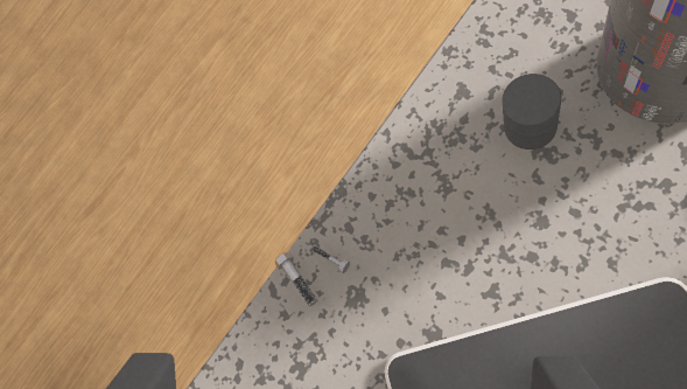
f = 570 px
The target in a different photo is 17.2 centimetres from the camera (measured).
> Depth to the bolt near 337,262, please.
about 30.7 centimetres
